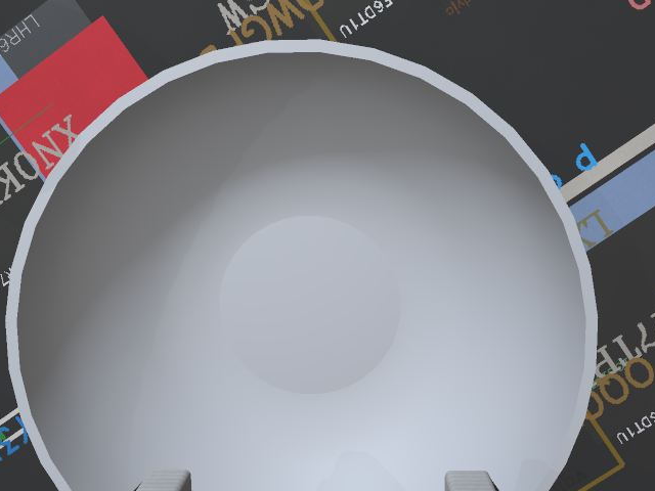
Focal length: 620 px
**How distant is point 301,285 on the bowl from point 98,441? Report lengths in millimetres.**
77

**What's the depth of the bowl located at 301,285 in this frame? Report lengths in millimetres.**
205

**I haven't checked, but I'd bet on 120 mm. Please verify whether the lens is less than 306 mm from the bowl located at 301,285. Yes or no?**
Yes.

